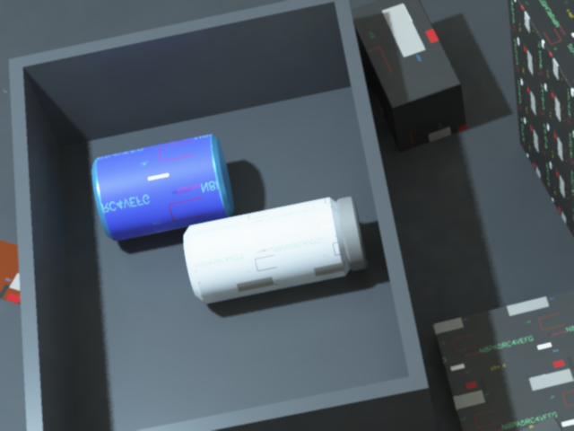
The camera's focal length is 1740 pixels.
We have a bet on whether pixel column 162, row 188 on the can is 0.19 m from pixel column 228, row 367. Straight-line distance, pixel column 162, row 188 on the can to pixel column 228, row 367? Roughly 0.16 m.
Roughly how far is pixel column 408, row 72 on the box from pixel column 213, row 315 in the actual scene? Roughly 0.27 m.
